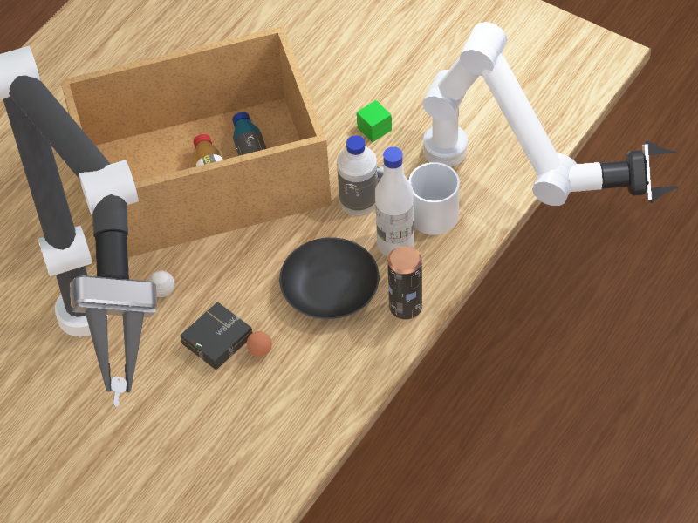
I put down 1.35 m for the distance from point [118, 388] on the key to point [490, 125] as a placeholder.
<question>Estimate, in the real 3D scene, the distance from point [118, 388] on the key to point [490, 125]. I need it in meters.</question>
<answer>0.97</answer>
